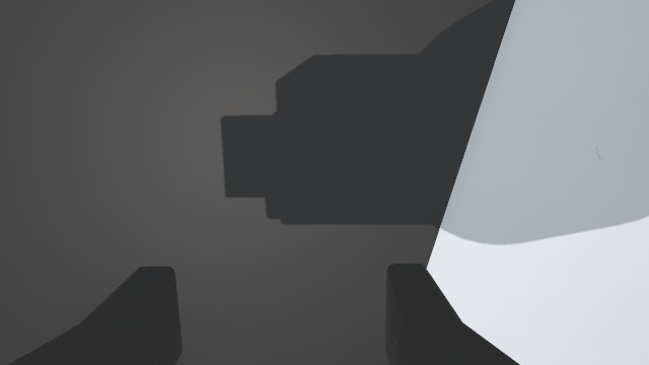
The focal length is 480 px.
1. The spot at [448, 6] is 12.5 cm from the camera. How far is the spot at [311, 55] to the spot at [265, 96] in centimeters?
1.7 centimeters
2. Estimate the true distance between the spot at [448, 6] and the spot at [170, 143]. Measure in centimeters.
8.5 centimeters
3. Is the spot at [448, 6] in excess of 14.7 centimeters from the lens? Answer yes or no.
No
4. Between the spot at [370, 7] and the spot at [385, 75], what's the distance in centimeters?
1.8 centimeters
